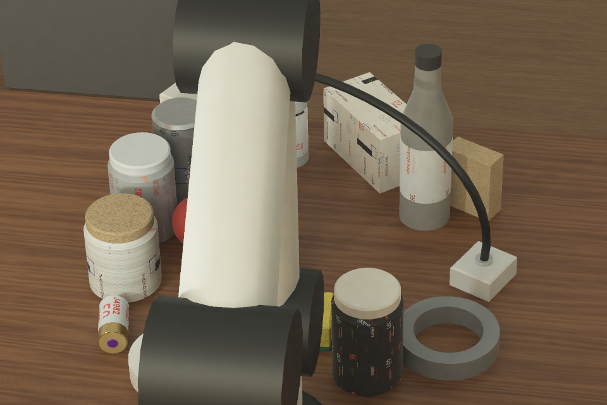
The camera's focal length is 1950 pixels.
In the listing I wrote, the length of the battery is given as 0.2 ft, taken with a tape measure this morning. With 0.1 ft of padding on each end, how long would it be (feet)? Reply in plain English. Going by the figure you gave, it's 0.4 ft.
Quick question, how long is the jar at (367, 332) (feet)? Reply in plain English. 0.4 ft.
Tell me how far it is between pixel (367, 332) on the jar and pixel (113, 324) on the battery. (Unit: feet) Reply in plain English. I get 0.9 ft.
